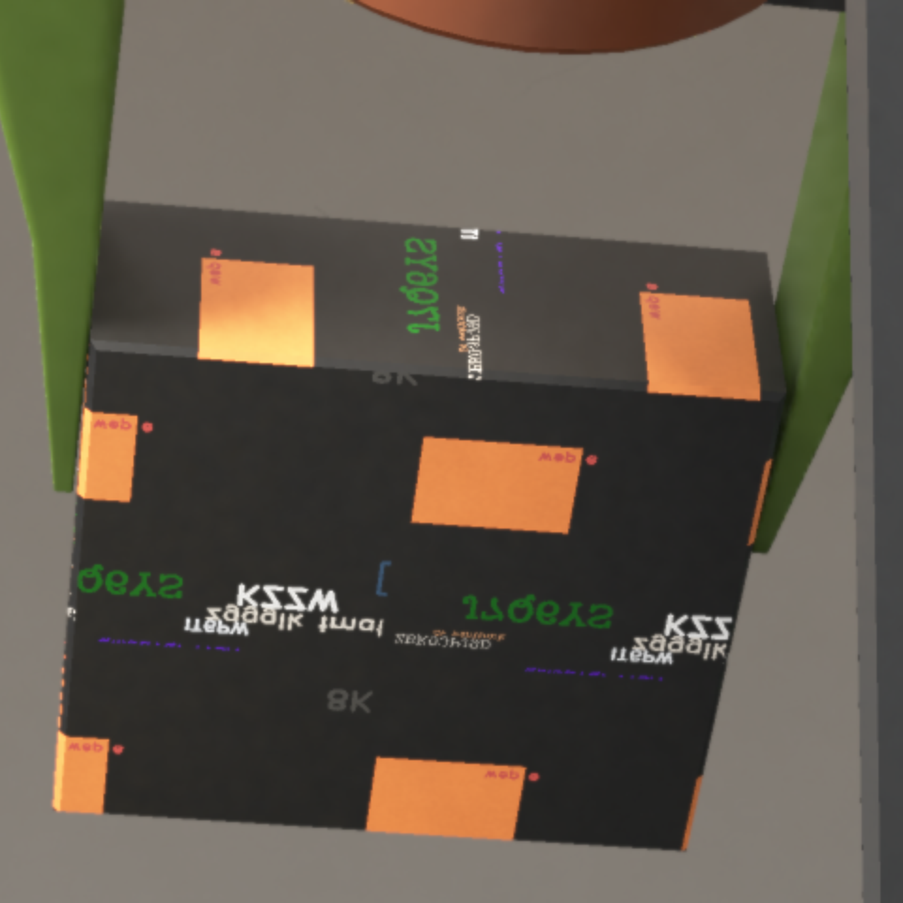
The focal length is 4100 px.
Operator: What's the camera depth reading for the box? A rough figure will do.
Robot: The camera is 48 centimetres from the box.
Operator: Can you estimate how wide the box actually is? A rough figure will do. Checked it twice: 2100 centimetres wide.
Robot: 2100 centimetres can't be right. It looks like about 8 centimetres.
